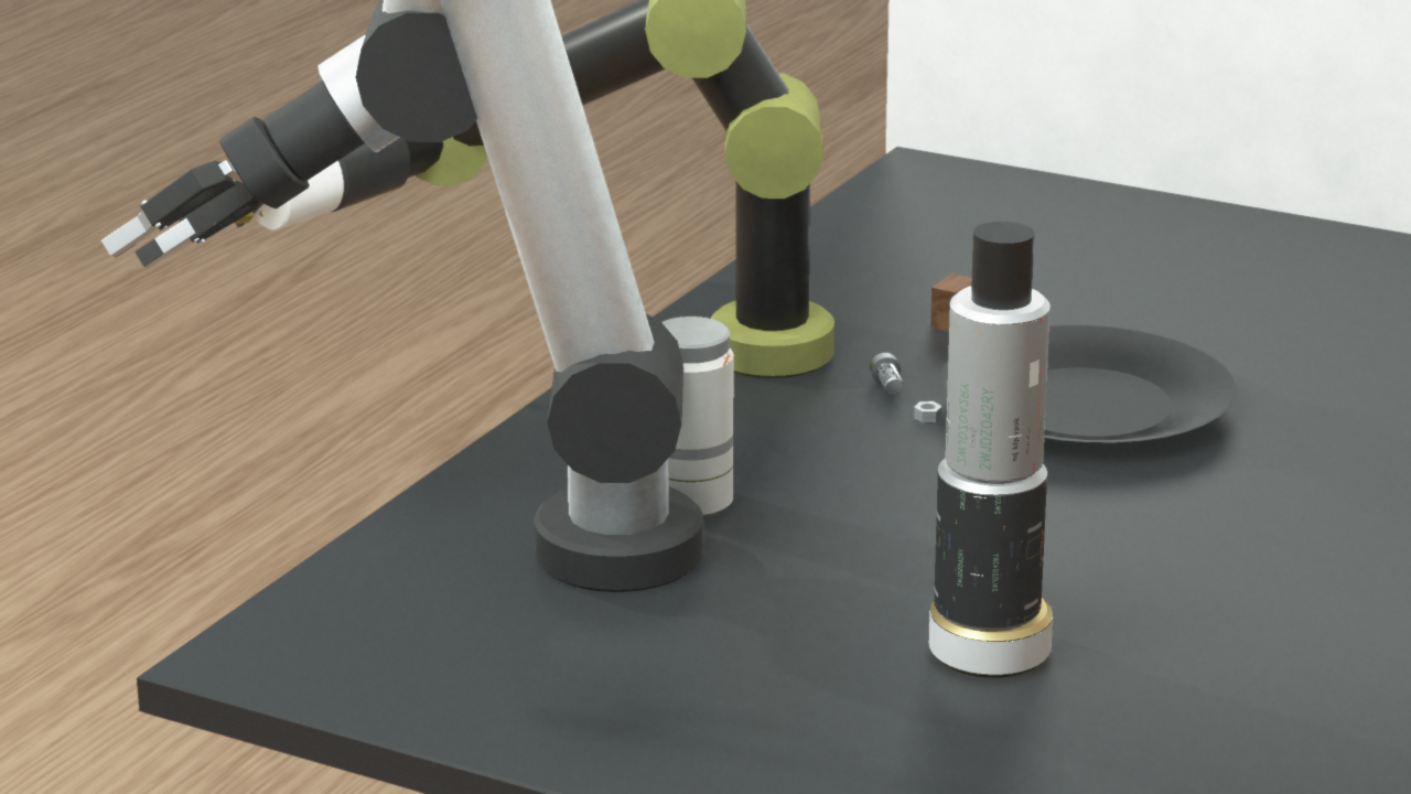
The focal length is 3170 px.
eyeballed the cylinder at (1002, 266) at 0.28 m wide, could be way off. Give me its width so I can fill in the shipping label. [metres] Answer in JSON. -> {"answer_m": 0.04}
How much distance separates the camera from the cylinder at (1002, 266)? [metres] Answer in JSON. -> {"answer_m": 2.07}
